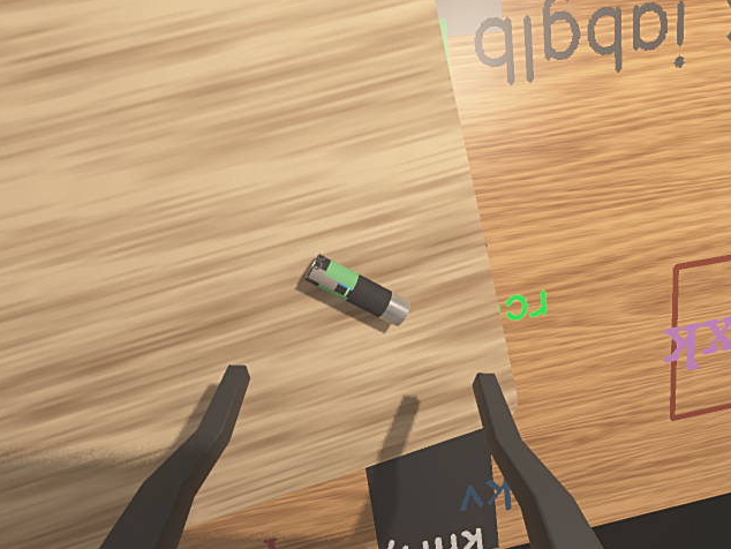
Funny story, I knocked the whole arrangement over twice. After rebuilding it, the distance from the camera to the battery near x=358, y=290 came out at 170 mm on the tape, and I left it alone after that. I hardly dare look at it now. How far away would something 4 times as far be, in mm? 680 mm
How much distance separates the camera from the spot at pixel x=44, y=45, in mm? 151 mm
